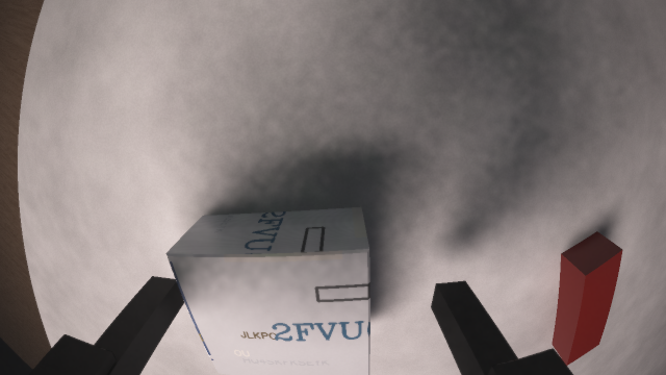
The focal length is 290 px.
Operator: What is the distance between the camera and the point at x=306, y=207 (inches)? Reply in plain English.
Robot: Roughly 4.9 inches.
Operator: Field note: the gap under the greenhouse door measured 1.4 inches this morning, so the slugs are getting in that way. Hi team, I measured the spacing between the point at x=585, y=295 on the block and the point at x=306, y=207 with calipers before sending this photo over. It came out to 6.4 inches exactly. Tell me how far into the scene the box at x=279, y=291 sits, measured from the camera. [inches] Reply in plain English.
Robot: Depth: 3.8 inches.
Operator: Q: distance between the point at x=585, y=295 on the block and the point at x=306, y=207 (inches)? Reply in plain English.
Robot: It comes to 6.4 inches.
